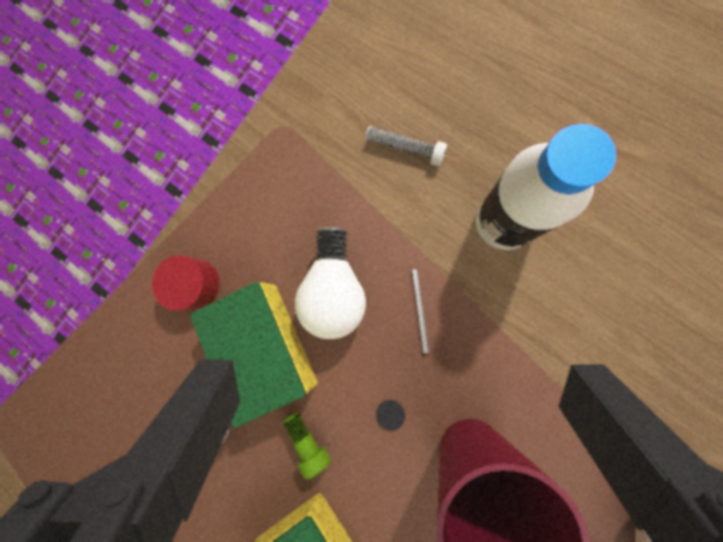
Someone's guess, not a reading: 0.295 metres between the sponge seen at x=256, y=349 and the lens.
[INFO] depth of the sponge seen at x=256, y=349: 0.266 metres
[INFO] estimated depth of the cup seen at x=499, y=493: 0.25 metres
